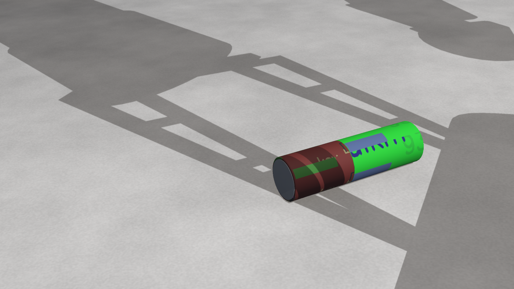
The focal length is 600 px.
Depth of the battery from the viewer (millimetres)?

about 184 mm

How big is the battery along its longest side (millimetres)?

about 52 mm

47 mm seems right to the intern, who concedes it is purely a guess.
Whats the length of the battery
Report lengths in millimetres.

about 52 mm

